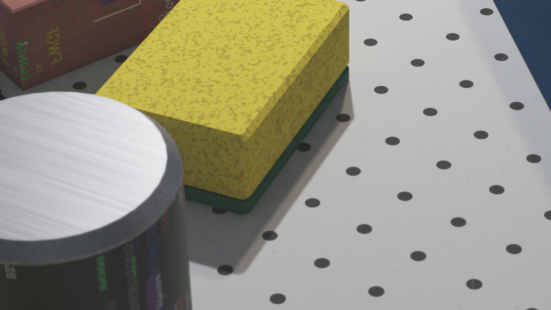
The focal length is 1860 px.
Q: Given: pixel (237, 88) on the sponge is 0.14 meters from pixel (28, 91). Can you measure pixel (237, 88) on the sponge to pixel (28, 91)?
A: 0.14 meters
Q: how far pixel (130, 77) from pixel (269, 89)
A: 0.069 meters
